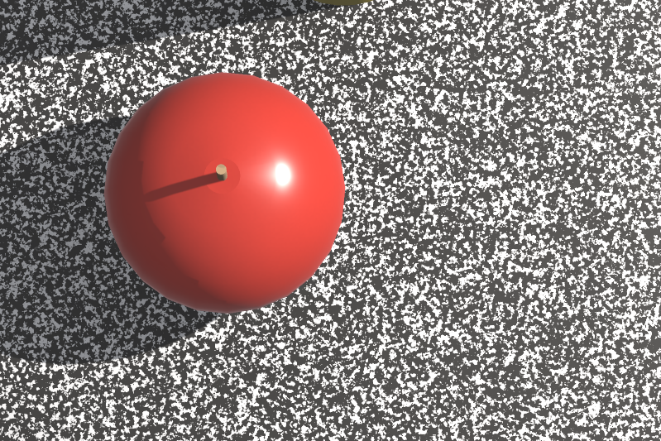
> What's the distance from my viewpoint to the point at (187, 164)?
I'd estimate 22.8 inches.
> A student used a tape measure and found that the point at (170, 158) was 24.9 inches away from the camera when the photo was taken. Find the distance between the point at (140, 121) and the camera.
It's 25.4 inches away.
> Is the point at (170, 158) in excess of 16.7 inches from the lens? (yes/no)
Yes.
